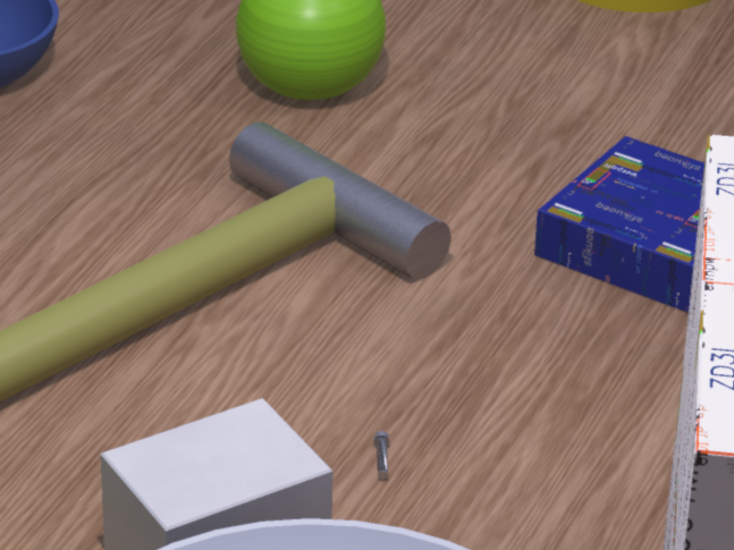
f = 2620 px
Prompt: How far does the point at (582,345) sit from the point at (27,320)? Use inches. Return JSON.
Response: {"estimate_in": 8.8}

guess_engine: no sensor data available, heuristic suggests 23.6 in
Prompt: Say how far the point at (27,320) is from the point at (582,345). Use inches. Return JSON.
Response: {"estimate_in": 8.8}

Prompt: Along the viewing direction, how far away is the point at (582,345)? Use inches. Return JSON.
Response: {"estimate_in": 41.8}

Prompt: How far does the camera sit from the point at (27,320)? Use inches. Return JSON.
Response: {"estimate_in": 40.3}

